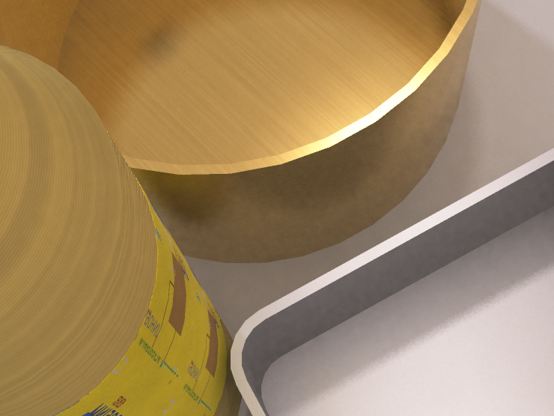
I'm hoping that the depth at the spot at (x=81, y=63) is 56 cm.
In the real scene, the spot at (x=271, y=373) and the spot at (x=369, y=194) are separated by 7.3 cm, point to point.
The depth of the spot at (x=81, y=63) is 41.7 cm.
